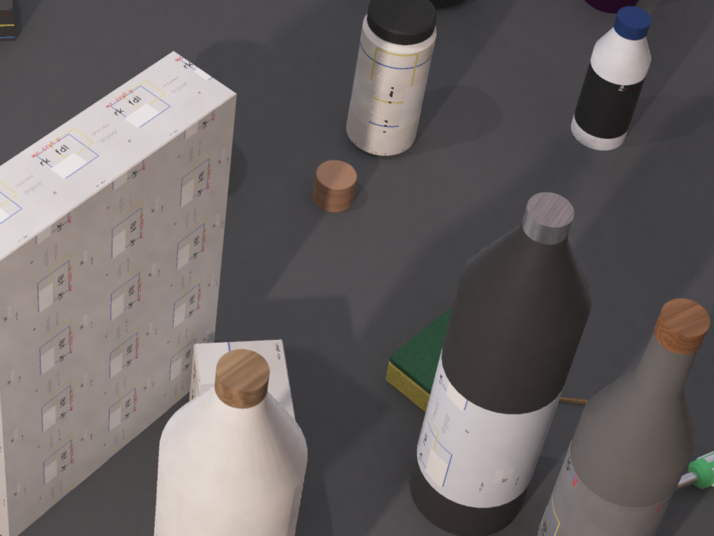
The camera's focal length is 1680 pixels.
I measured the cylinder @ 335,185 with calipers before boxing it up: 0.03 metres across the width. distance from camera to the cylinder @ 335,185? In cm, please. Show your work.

Actual span = 3.0 cm, as given
Opposite edges: (315, 183), (354, 189)
Apparent span = sqrt((354 - 315)^2 + (189 - 183)^2) = 39 px
Depth = focal length * actual span / apparent span = 1680 * 3.0 / 39 = 129.2 cm
